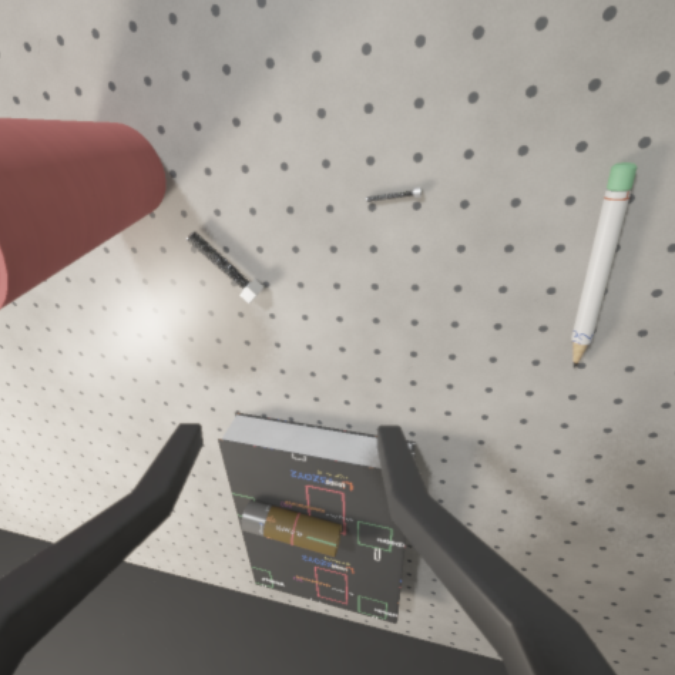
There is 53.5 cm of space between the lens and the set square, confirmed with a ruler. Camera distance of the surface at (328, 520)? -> 29 cm
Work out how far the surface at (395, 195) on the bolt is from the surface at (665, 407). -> 17.8 cm
